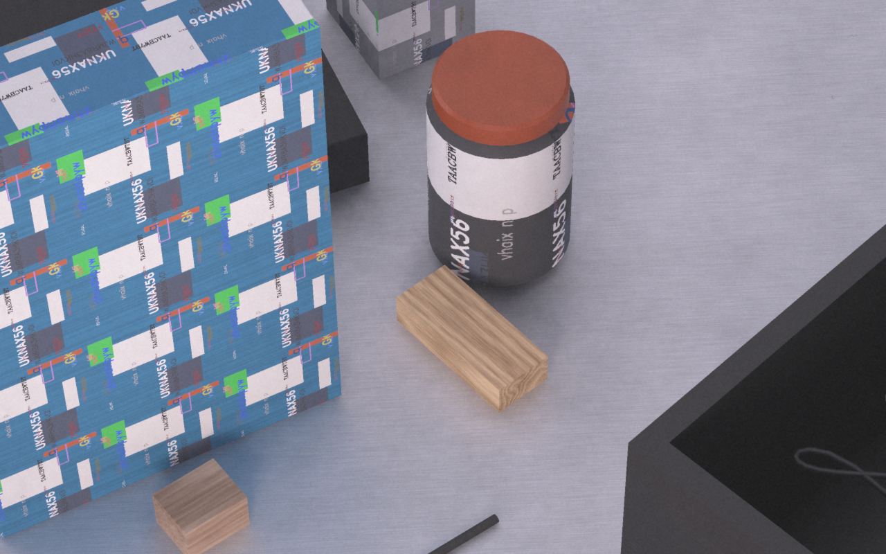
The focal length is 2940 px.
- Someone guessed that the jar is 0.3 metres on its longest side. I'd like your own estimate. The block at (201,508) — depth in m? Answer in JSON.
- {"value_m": 1.5}
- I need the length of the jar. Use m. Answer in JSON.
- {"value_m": 0.14}
